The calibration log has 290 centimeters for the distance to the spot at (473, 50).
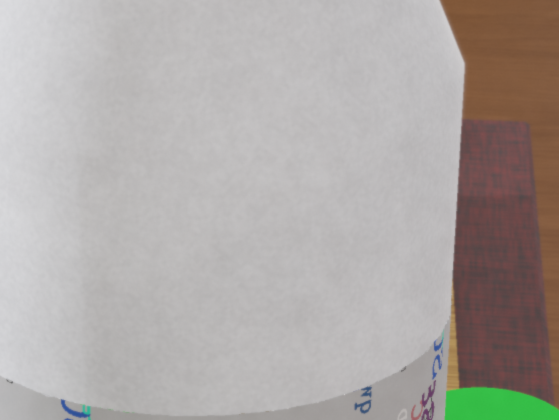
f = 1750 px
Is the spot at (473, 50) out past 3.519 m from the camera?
nope
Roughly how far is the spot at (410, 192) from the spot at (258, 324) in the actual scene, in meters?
0.025 m
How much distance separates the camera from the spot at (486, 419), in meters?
0.298 m
